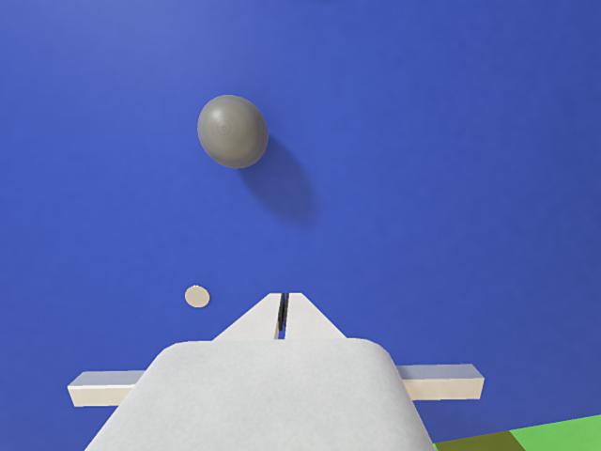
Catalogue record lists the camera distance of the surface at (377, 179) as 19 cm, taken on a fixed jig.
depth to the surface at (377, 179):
19 cm
